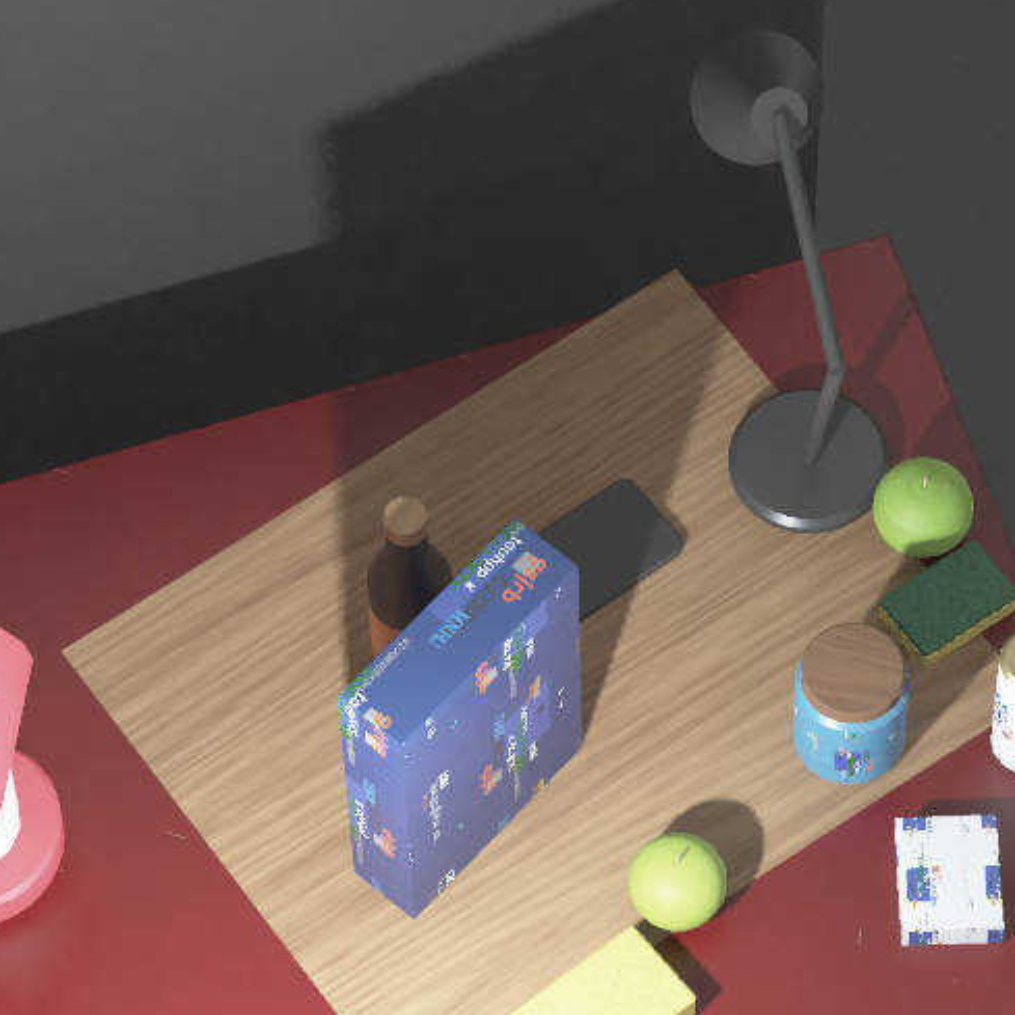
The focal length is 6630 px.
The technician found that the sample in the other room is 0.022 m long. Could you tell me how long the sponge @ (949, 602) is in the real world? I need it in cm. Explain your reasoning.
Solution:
Depth ≈ 475.6 cm
Endpoints: (898, 636), (999, 570)
Span in pixels = √((999 − 898)² + (636 − 570)²) = 121 px
True span = depth × span in pixels ÷ focal length = 475.6 × 121 ÷ 6630 = 8.7 cm
